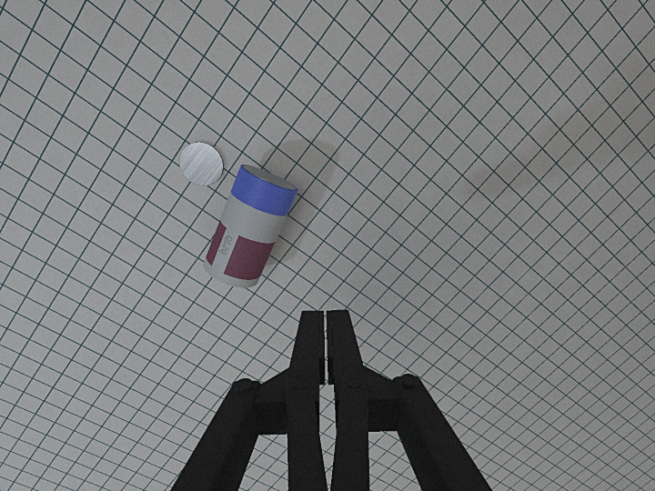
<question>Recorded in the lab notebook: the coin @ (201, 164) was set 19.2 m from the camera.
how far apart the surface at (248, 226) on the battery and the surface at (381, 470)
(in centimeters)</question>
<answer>24.5 cm</answer>
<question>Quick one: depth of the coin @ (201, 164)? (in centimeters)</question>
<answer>That 19.2 m doesn't fit this picture. I'd estimate 19.2 cm.</answer>
